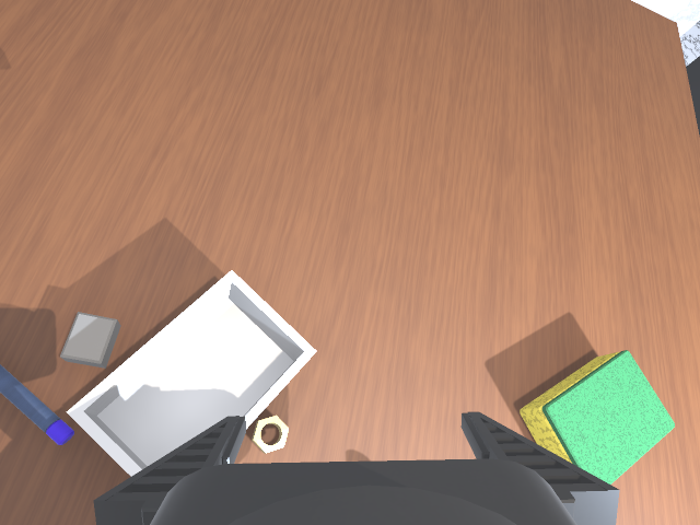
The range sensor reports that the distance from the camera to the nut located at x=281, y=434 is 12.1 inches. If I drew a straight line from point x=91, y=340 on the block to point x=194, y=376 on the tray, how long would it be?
It comes to 2.7 inches.
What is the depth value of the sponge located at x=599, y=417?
Depth: 14.1 inches.
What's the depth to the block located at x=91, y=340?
Depth: 11.2 inches.
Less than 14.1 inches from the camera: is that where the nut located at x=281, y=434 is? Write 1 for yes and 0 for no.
1
